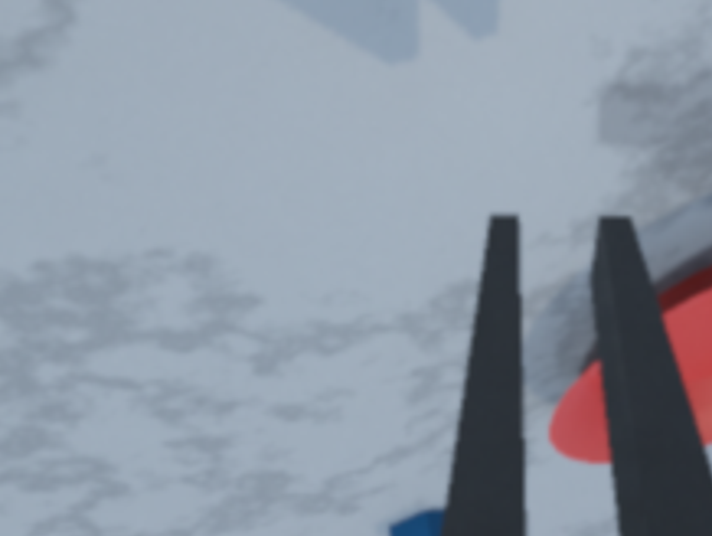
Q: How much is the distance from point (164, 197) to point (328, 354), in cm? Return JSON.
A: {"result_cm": 8}
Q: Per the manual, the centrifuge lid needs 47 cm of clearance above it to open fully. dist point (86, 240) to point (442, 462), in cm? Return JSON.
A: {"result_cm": 18}
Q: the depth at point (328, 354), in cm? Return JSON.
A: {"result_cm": 20}
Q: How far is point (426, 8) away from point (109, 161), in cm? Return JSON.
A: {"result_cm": 6}
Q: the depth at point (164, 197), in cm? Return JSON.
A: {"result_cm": 14}
